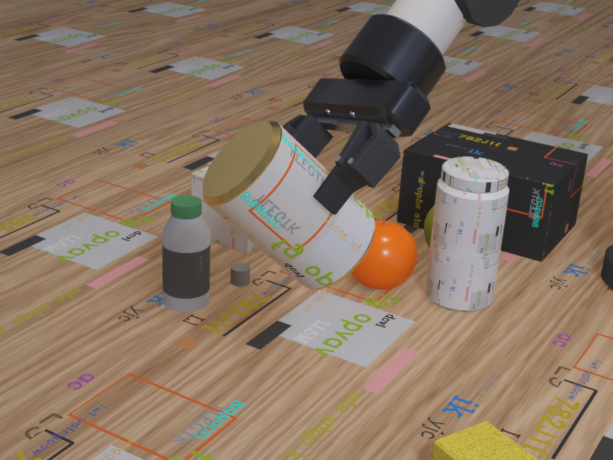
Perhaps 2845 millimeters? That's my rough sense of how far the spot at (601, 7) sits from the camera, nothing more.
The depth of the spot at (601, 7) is 2492 millimeters.
